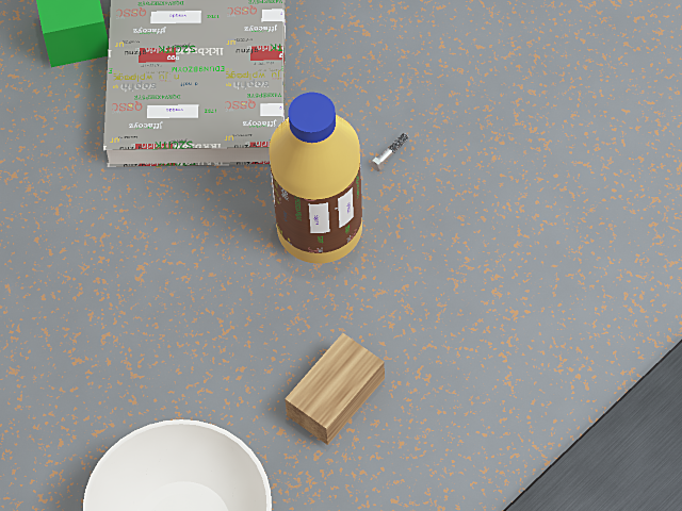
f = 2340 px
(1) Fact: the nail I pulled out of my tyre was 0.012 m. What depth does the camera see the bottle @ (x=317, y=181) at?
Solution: About 1.51 m.
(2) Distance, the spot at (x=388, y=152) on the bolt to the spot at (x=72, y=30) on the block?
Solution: About 0.24 m.
